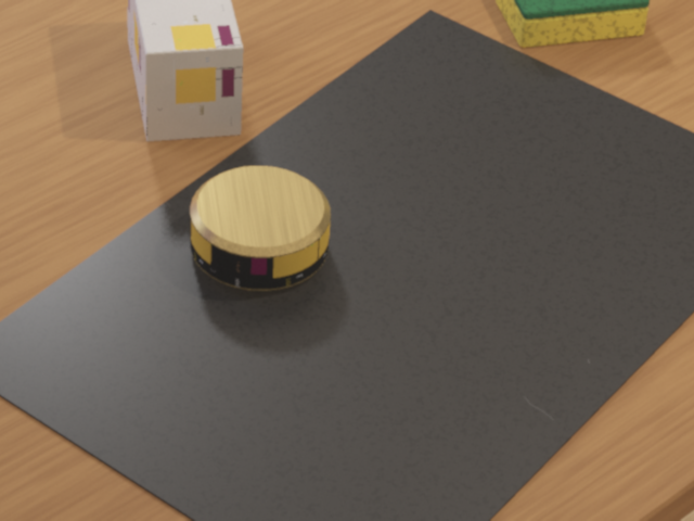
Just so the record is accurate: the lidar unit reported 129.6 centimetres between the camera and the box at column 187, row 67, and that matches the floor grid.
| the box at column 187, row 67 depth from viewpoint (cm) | 129.6 |
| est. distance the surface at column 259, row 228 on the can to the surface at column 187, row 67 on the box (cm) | 14.2 |
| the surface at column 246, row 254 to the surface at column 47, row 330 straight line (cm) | 12.5 |
